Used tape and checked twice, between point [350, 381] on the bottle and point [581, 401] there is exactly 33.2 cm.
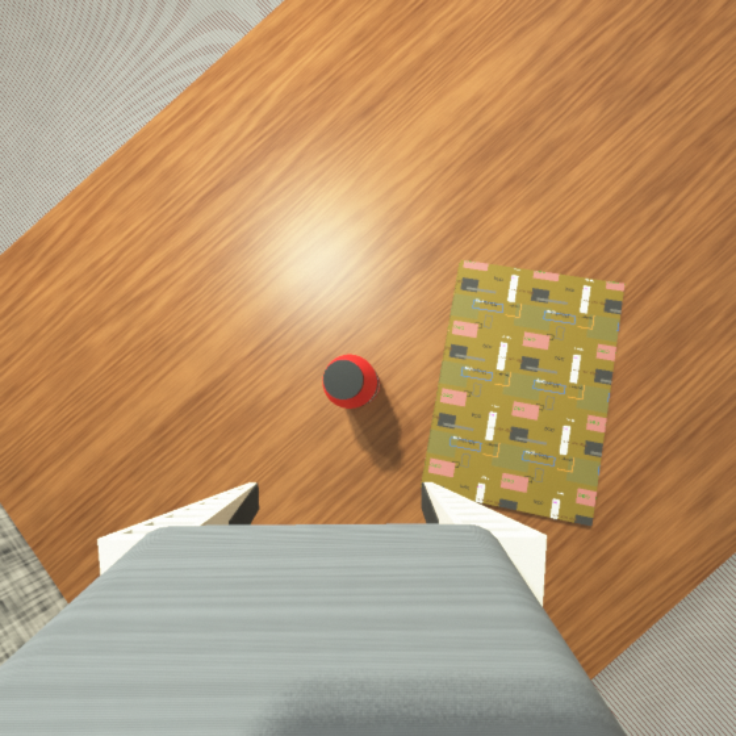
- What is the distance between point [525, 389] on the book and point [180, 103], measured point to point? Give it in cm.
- About 71.9 cm.
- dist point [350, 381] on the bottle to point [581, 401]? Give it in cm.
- 33.2 cm.
